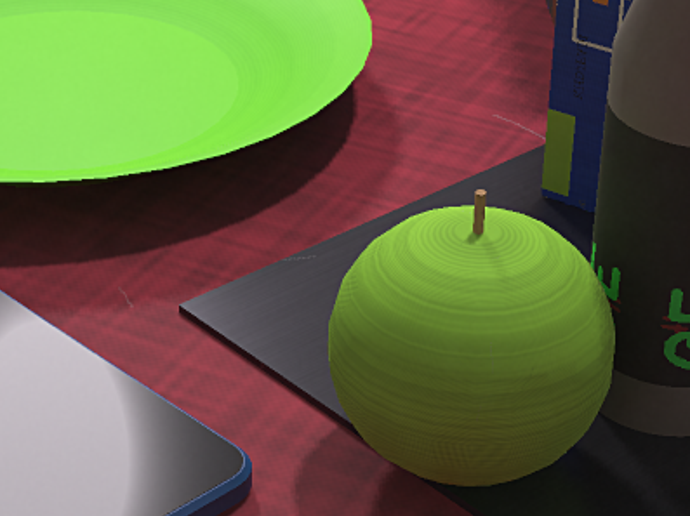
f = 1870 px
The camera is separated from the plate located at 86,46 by 0.642 m.
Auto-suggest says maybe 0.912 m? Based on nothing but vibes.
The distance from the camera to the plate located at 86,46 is 0.642 m.
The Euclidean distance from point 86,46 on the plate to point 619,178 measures 0.262 m.
